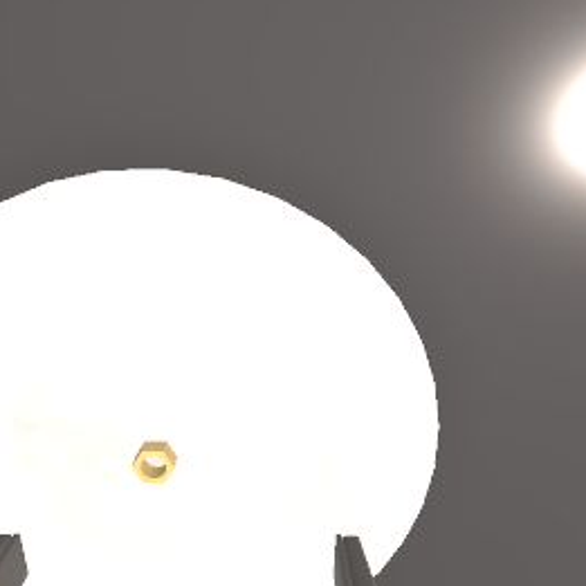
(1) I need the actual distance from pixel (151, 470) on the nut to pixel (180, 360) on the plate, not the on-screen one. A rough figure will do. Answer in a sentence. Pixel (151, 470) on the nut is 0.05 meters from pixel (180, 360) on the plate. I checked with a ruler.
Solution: That's given as 0.05 meters.
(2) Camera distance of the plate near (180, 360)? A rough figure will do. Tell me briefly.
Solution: 0.19 meters.
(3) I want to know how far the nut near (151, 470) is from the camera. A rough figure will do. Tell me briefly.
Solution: 0.2 meters.
